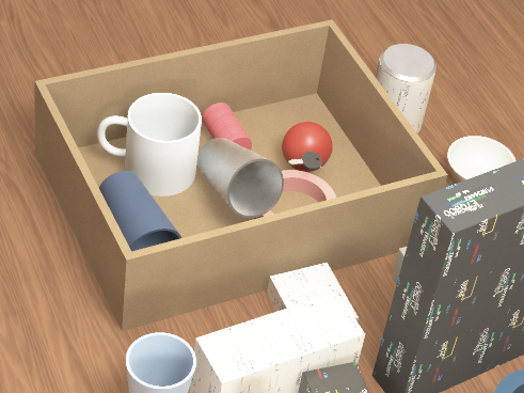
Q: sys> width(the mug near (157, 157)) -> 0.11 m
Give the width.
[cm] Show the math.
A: True size ≈ 11.0 cm (given)
There's nothing to calculate: the width is 11.0 cm.
